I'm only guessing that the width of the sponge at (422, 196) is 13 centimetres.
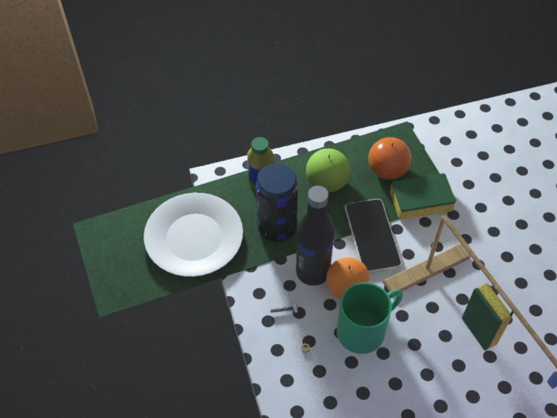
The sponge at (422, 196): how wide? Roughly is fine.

7 centimetres or so.

